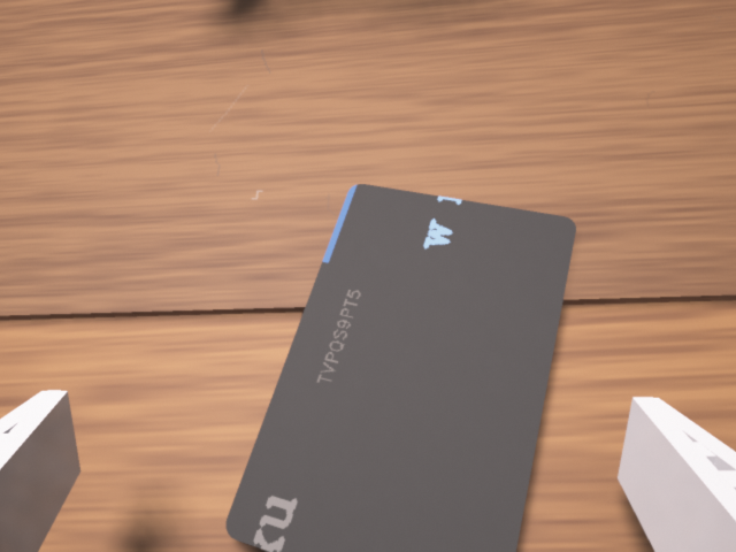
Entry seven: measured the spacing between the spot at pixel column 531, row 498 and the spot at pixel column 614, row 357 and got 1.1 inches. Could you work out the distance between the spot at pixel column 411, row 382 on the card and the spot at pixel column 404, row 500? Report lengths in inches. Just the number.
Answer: 0.8
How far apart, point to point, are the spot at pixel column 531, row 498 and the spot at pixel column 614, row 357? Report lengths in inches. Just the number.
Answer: 1.1
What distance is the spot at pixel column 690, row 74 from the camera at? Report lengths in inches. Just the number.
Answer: 5.5
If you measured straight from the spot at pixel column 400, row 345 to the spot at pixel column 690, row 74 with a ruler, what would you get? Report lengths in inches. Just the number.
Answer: 3.3
